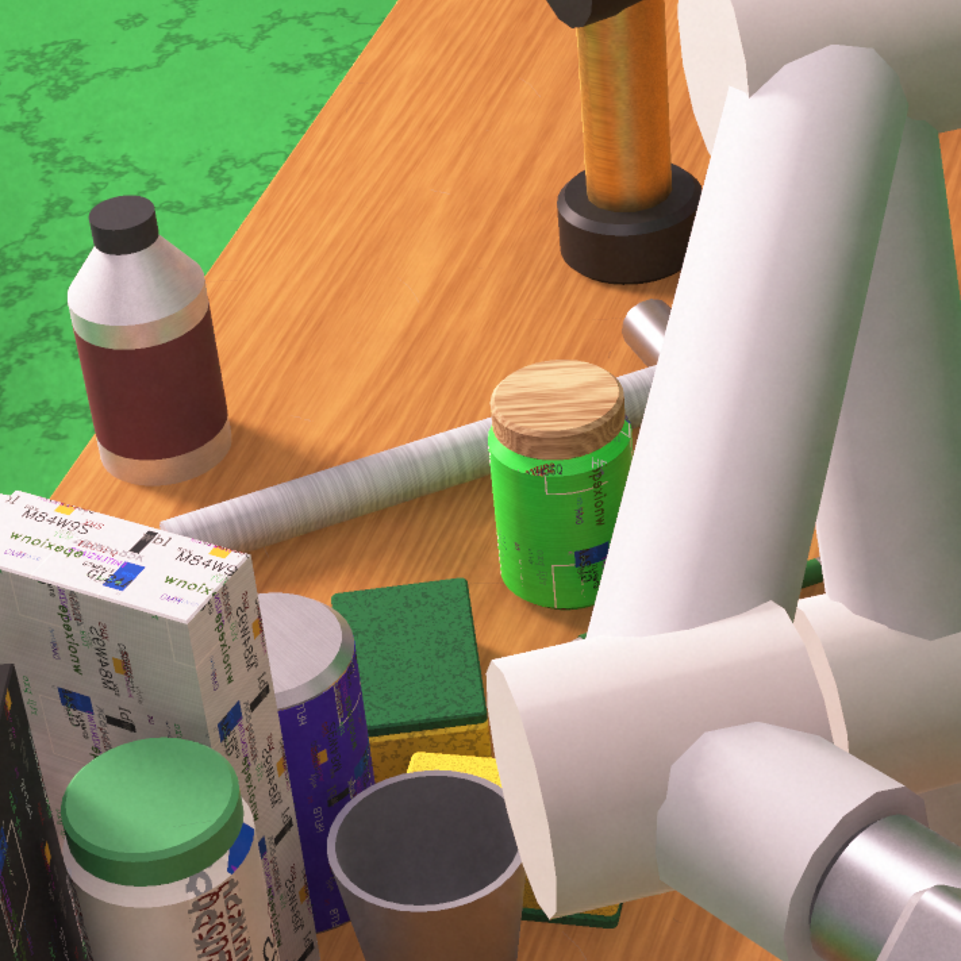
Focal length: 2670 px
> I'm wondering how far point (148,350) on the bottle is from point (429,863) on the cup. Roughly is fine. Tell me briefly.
Straight-line distance, point (429,863) on the cup to point (148,350) on the bottle: 33cm.
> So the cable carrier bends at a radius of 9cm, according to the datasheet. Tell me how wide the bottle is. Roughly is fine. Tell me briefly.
Width-wise, the bottle comes in at 6cm.
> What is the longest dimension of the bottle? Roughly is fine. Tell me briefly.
The span of the bottle along its longest direction is 14cm.
